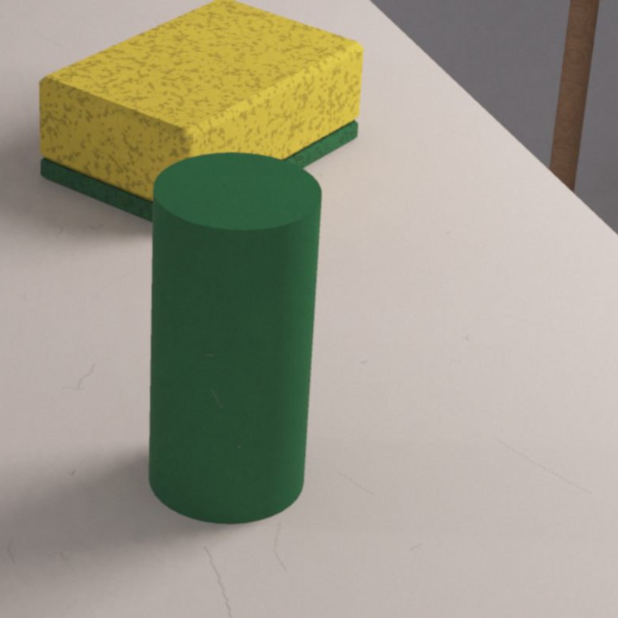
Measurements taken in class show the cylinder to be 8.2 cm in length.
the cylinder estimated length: 8.2 cm
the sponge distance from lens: 56.5 cm
